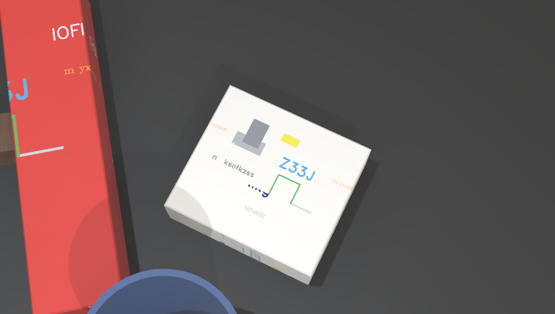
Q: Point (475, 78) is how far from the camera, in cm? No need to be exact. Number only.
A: 47
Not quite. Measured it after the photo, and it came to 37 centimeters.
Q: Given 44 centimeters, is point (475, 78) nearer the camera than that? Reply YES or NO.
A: YES
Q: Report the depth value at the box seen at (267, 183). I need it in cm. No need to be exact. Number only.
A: 33
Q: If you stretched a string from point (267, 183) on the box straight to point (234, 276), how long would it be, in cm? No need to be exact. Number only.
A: 4
